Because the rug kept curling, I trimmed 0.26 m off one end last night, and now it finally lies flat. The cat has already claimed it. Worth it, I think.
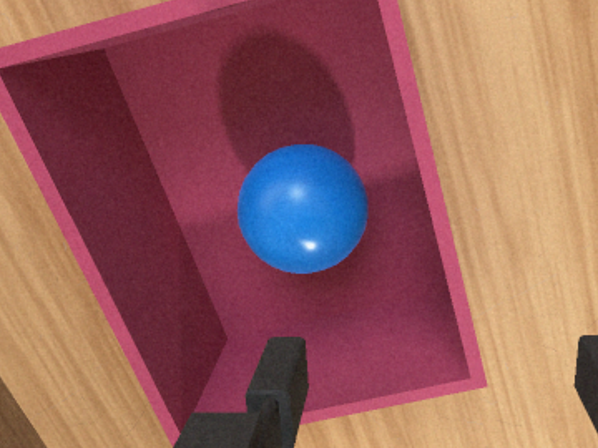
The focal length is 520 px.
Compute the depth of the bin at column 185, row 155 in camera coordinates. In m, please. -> Roughly 0.264 m from the viewpoint.
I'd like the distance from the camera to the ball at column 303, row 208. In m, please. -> Roughly 0.206 m.
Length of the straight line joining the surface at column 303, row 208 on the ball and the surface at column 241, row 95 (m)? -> Around 0.073 m, point to point.
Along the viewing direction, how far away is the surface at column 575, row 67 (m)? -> The camera is 0.218 m from the surface at column 575, row 67.
